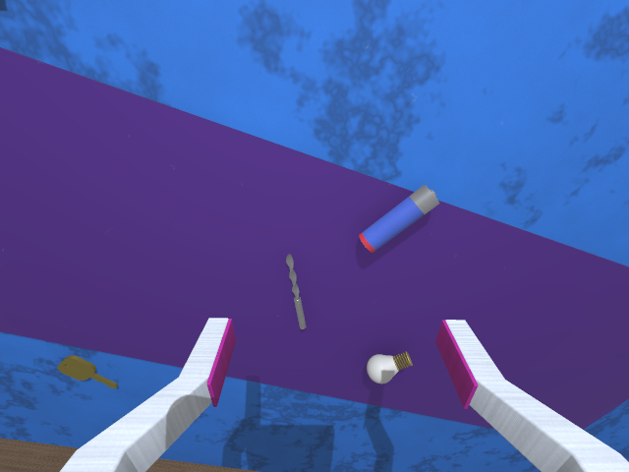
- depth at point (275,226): 19.1 cm
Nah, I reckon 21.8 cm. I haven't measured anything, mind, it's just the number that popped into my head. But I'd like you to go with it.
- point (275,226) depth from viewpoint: 19.1 cm
